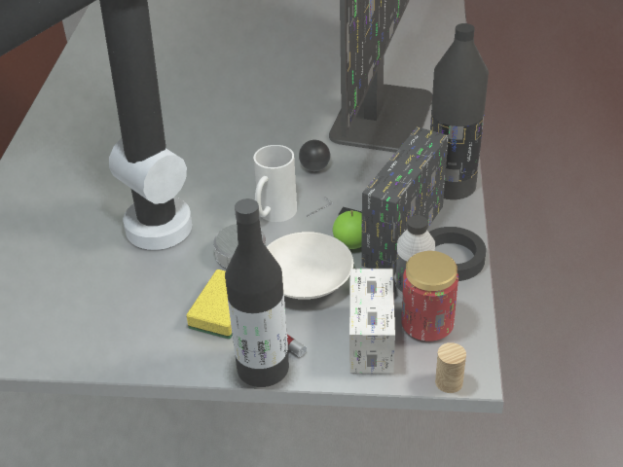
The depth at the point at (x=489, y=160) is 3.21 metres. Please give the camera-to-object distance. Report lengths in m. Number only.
3.21

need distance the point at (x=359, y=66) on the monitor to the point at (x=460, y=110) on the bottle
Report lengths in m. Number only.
0.18

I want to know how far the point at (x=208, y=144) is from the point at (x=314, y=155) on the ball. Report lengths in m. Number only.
0.23

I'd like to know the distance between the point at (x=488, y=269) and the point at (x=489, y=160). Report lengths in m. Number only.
1.83

